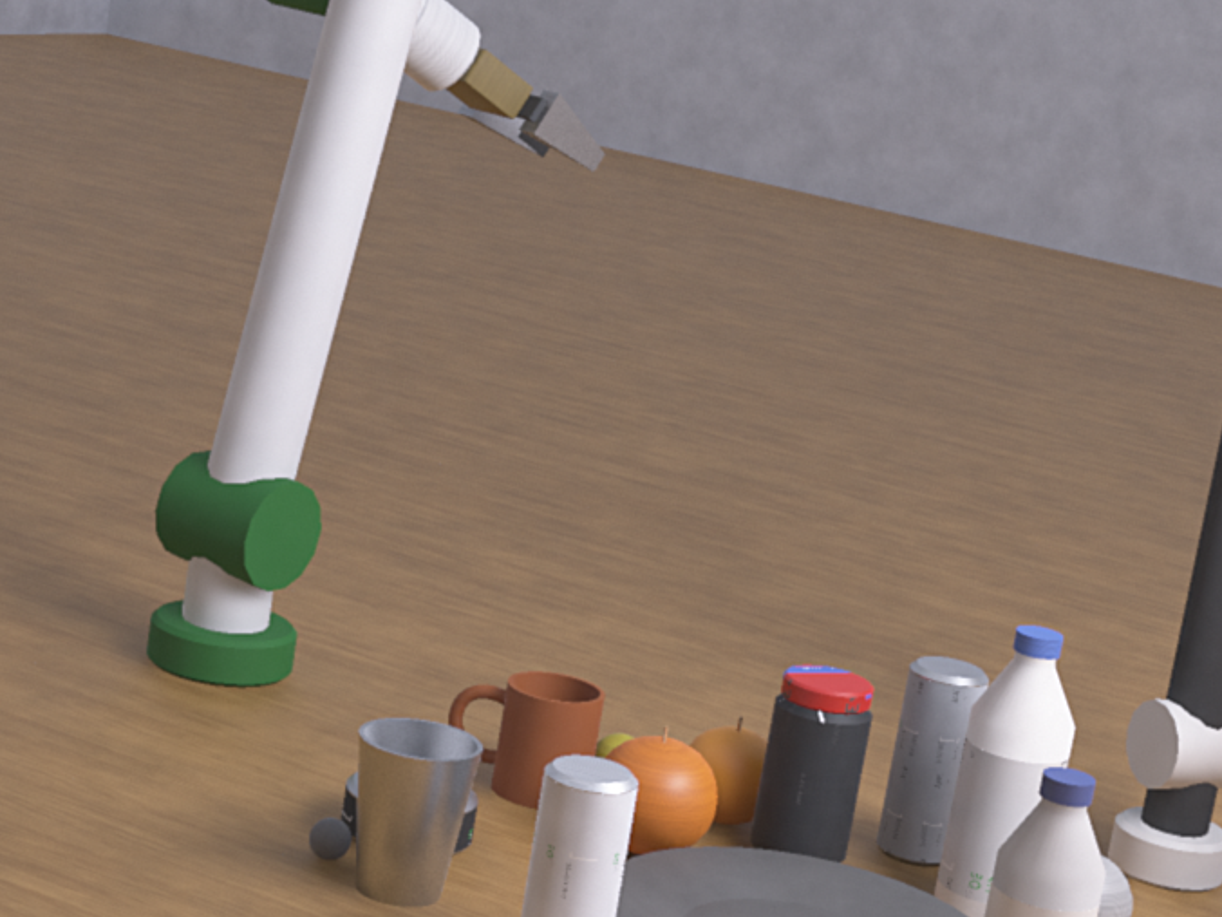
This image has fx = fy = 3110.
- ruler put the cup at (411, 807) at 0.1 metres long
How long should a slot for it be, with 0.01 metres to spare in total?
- 0.11 metres
